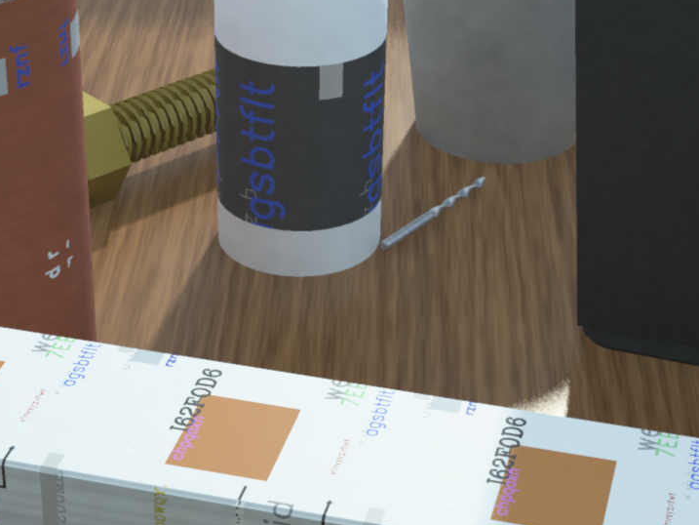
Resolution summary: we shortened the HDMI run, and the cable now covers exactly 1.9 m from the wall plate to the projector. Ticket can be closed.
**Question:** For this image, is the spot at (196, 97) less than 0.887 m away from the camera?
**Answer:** Yes

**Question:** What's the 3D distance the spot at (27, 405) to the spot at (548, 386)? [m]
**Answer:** The straight-line distance between the spot at (27, 405) and the spot at (548, 386) is 0.198 m.

